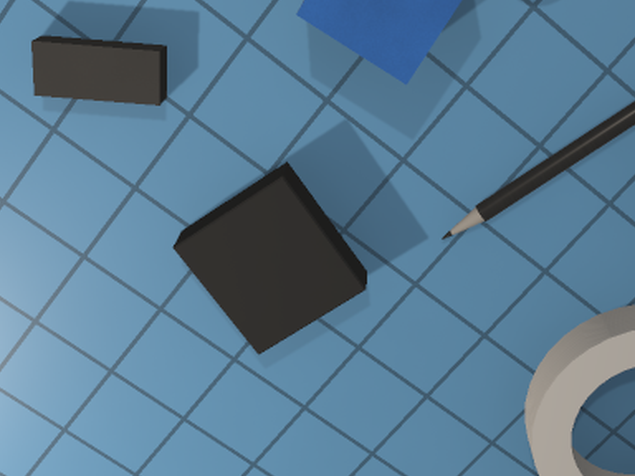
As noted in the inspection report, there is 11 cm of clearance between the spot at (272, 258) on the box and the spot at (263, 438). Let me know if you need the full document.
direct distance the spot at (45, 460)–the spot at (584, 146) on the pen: 30.7 cm.
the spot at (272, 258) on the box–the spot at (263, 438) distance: 11 cm.
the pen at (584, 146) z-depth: 41.4 cm.
